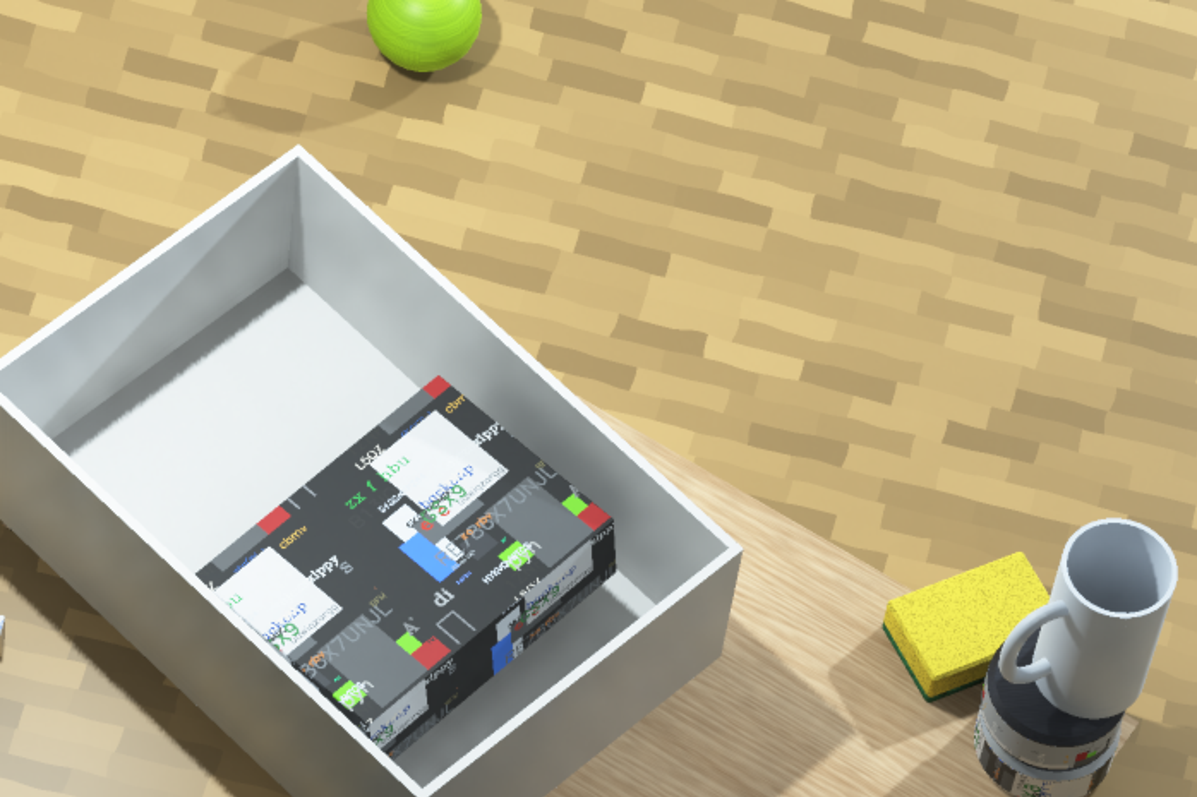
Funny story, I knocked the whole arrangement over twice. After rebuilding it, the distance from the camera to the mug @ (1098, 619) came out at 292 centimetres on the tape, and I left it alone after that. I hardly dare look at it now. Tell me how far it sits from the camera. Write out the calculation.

Depth = 292.0 cm (given)
So the depth is 292.0 cm.
